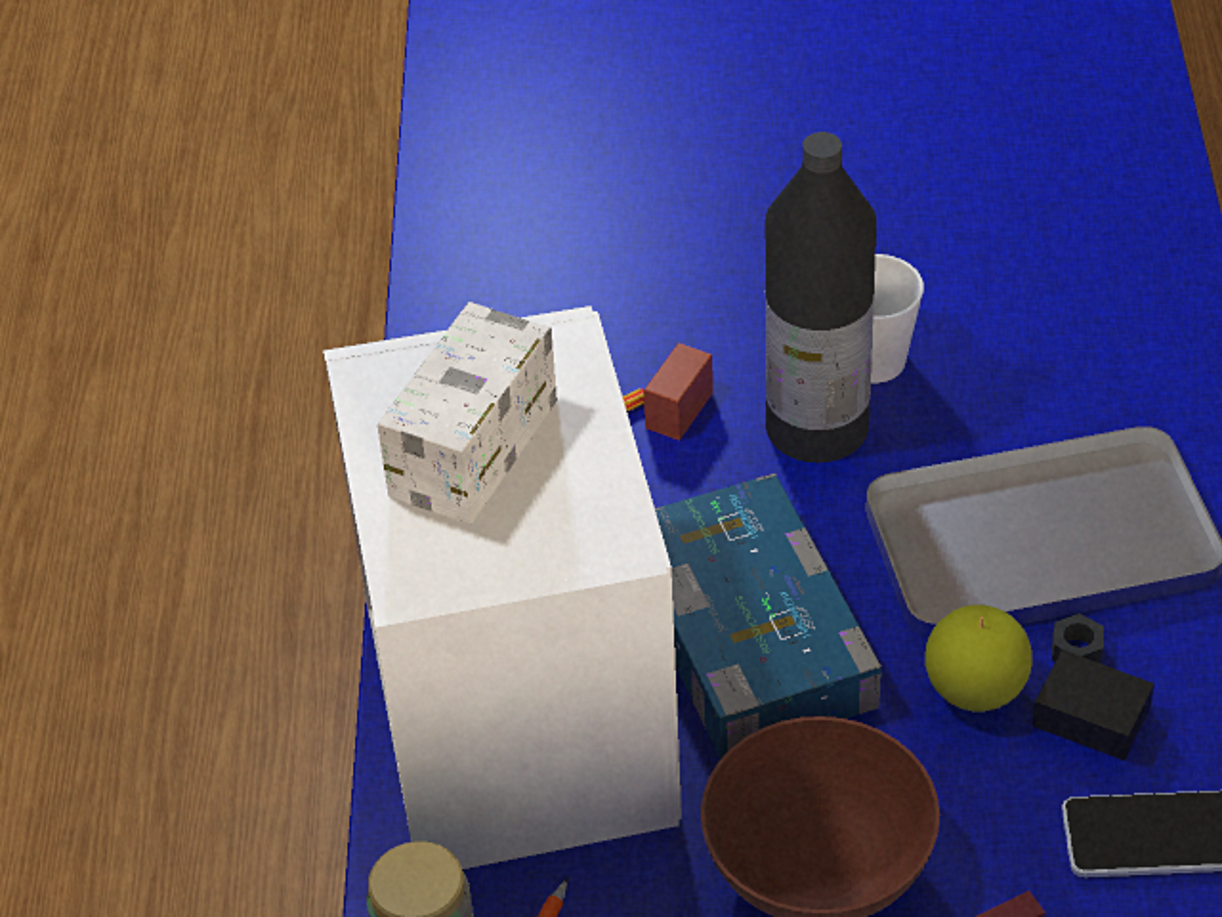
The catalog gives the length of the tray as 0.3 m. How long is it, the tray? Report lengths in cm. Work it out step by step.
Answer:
True span ≈ 30.0 cm (as stated)
So the length is 30.0 cm.
